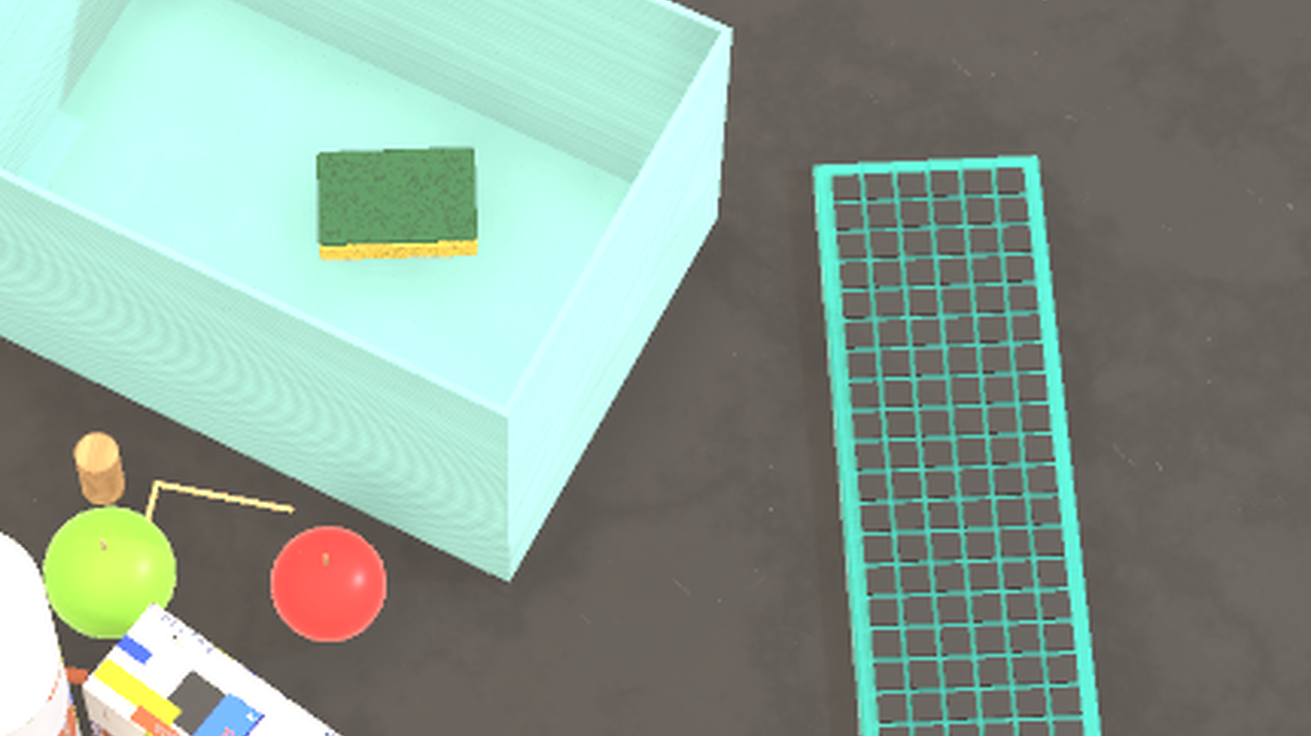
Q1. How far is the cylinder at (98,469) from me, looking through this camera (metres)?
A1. 2.52 m or so.

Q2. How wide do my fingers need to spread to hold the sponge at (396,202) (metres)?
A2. I'd put it at 0.06 m.

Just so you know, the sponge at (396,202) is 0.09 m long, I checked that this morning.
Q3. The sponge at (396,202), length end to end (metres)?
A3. The stated value is 0.09 m.

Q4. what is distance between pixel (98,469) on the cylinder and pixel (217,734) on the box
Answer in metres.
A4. 0.18 m

